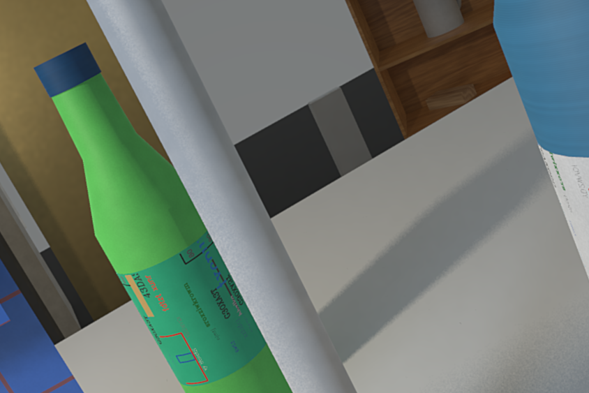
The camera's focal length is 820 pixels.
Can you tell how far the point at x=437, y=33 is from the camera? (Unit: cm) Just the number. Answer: 163.4
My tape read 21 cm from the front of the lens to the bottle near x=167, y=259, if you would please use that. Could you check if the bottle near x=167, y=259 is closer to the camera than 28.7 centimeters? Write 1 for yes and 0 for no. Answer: 1
